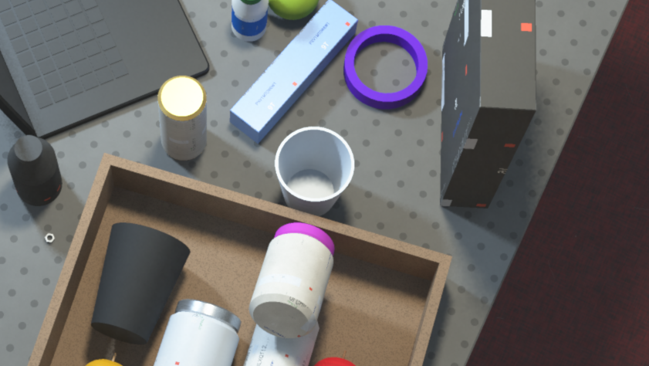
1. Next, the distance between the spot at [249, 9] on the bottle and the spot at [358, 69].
About 0.16 m.
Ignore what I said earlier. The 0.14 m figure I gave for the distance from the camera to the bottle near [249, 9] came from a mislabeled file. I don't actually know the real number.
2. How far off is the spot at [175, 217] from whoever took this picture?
That's 1.9 m.
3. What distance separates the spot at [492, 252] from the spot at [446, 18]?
0.3 m
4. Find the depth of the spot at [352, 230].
Somewhere near 1.83 m.
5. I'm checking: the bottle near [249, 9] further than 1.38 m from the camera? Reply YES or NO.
YES.
